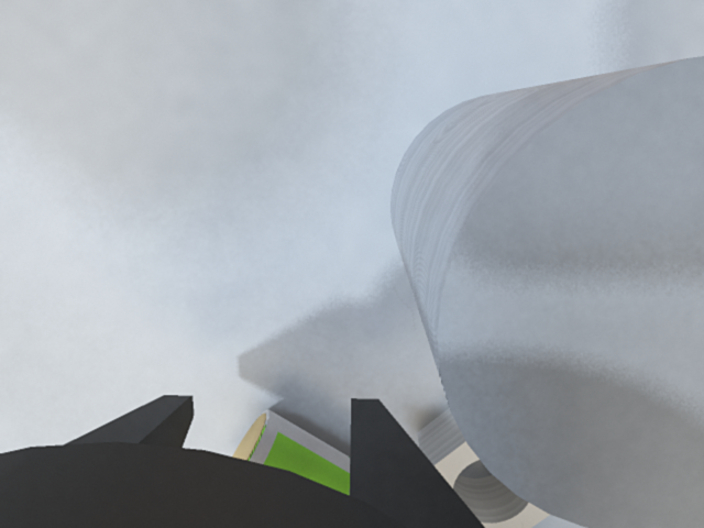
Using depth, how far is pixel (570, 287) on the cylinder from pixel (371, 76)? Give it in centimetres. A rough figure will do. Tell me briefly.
Roughly 8cm in a straight line.
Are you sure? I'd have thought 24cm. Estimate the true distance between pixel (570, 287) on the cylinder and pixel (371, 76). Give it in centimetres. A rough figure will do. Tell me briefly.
They're about 8cm apart.
